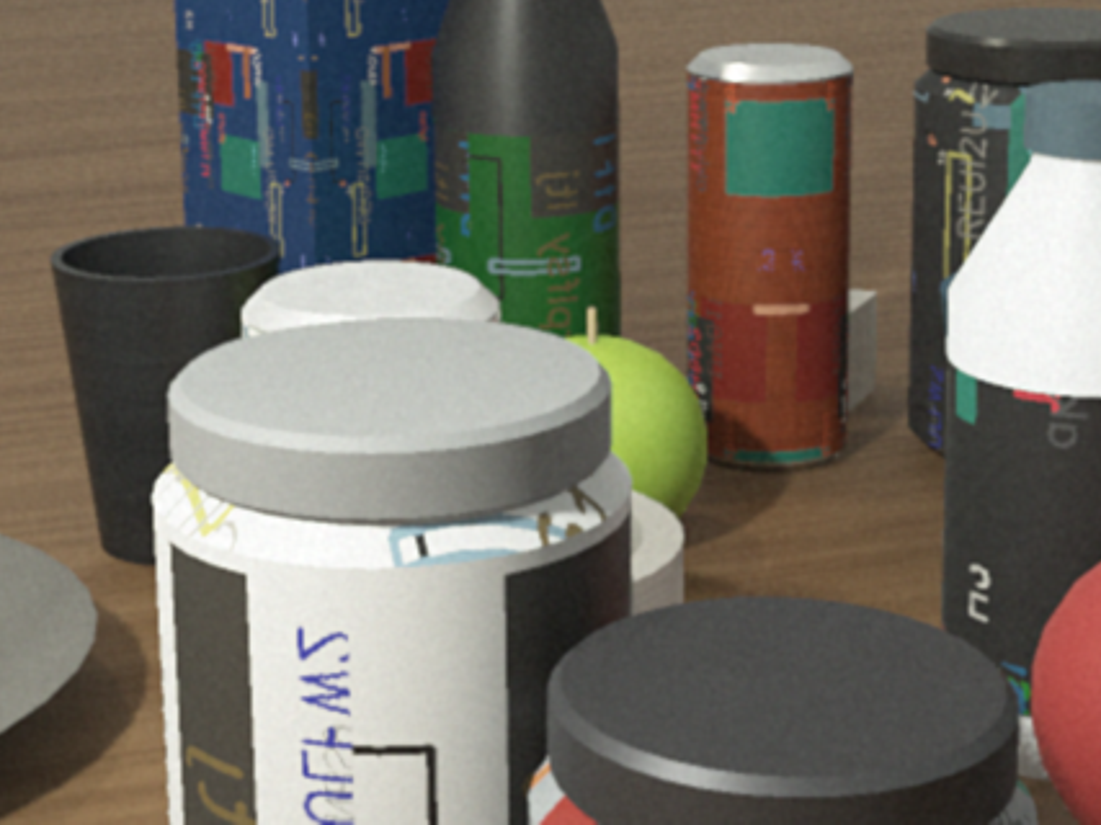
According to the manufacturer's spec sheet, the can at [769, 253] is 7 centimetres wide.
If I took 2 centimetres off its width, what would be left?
5 centimetres
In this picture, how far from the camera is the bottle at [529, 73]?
approximately 102 centimetres
